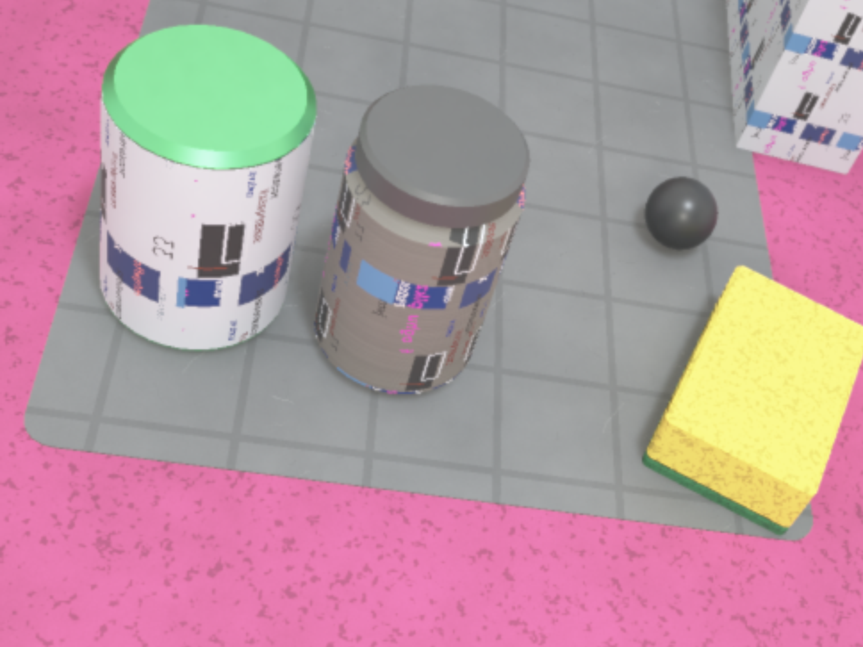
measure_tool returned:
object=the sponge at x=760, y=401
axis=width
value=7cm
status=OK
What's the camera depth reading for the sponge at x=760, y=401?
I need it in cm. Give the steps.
Actual size ≈ 7.0 cm, as given
Endpoints: (687, 364), (834, 437)
Size in the image = √((834 - 687)² + (437 - 364)²) = 164 px
Focal length ≈ 1310 px
Distance = focal length · actual size / size in the image = 1310 · 7.0 / 164 = 55.9 cm
